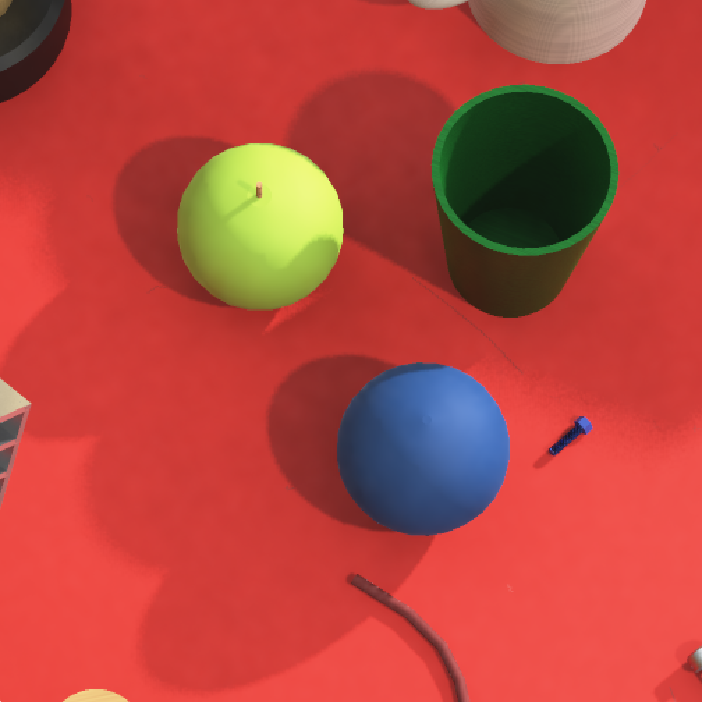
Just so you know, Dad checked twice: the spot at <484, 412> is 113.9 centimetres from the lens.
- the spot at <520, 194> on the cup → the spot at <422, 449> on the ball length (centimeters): 14.2
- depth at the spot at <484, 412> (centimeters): 113.9
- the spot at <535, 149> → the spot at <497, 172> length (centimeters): 2.2
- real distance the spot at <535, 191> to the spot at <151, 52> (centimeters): 17.3
